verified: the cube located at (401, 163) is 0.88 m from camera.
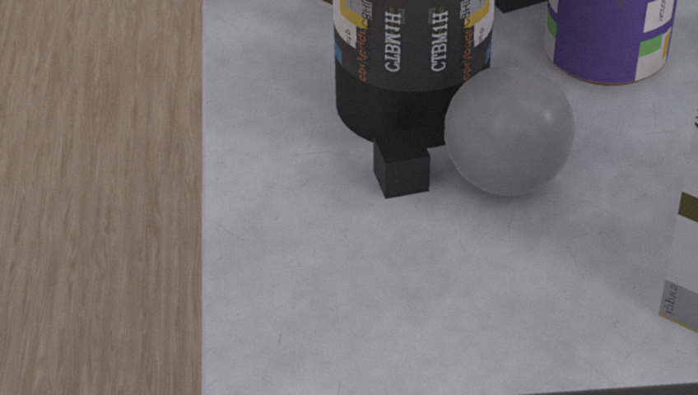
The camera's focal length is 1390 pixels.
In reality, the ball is 0.081 m wide.
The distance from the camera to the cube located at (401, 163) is 0.88 m.
